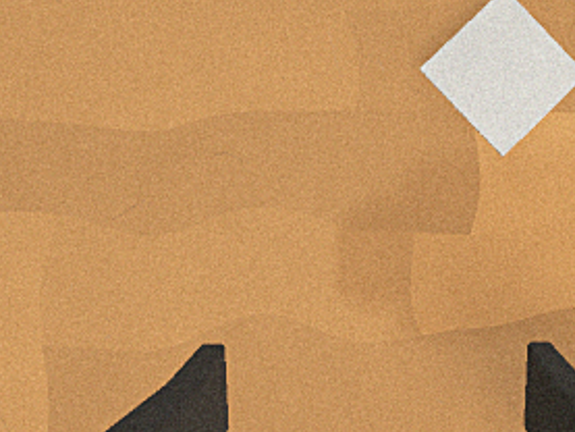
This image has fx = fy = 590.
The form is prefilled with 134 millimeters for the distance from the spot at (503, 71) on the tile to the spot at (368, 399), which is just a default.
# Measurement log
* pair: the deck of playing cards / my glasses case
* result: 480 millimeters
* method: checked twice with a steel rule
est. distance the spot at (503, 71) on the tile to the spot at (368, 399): 155 millimeters.
